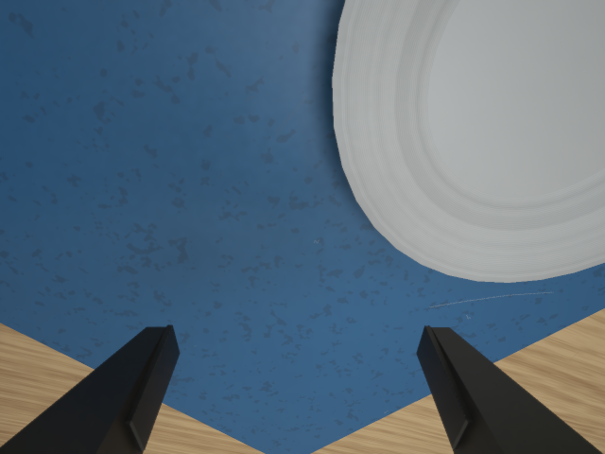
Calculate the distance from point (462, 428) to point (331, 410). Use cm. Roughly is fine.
I'd say 21 centimeters.
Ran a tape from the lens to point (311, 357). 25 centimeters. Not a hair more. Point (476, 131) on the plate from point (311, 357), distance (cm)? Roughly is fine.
Straight line: 19 centimeters.
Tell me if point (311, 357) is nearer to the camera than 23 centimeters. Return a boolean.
false
